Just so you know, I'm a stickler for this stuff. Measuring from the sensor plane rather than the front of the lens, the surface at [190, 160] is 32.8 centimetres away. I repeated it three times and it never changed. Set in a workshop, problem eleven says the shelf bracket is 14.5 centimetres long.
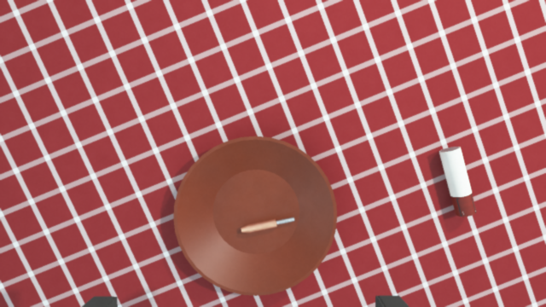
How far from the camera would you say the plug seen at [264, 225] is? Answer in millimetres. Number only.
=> 324
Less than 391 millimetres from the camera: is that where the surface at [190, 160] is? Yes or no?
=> yes
